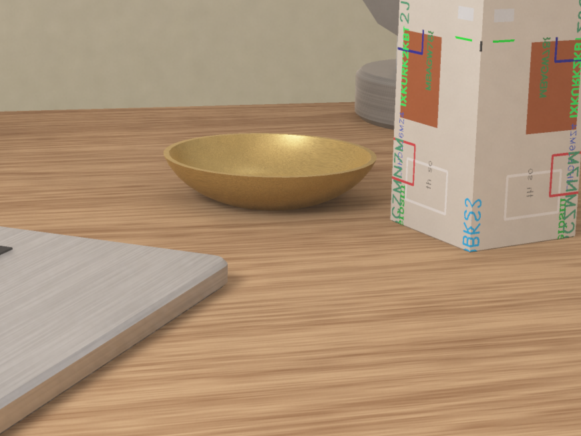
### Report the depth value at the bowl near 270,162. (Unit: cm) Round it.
~80 centimetres

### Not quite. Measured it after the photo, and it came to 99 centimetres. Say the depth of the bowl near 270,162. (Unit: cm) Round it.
99 centimetres

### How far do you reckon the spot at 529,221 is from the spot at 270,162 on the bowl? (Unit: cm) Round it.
~22 centimetres

